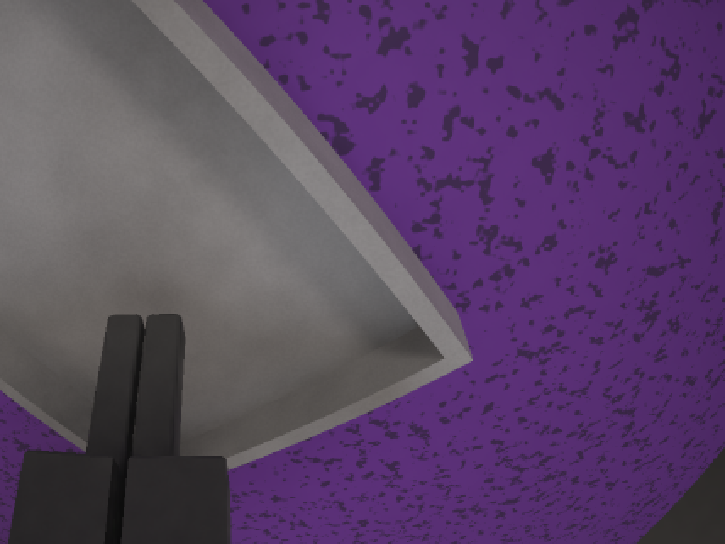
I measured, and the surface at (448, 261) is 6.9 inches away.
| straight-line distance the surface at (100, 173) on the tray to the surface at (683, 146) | 7.7 inches |
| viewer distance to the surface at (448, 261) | 6.9 inches |
